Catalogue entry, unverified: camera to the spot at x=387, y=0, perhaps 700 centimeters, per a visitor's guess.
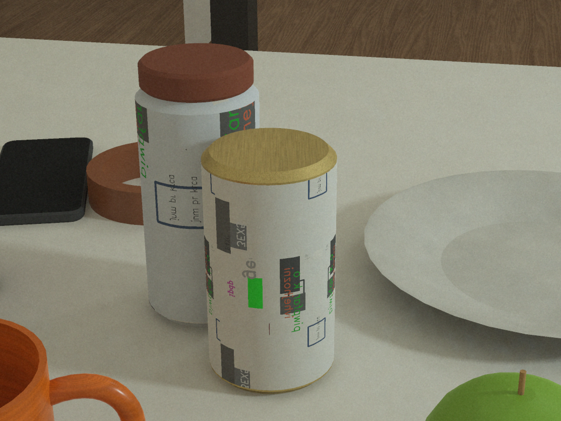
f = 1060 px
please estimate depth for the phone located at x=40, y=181 About 76.5 centimeters.
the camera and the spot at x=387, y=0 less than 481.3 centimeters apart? Yes.
